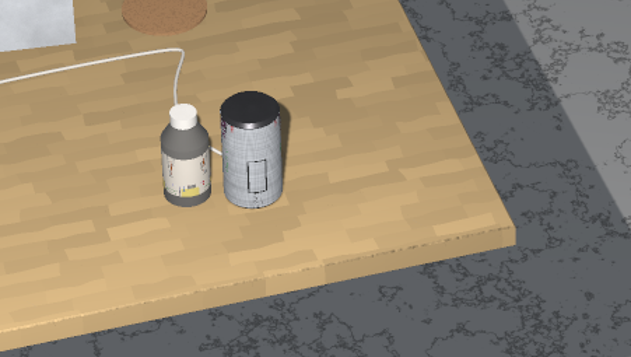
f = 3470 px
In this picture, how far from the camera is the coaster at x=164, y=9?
Estimated at 4.16 m.
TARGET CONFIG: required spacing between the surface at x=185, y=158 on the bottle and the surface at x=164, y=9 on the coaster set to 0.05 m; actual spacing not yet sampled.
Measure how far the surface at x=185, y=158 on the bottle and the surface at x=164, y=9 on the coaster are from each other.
Roughly 0.37 m in a straight line.
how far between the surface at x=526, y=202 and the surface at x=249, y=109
Close to 1.57 m.
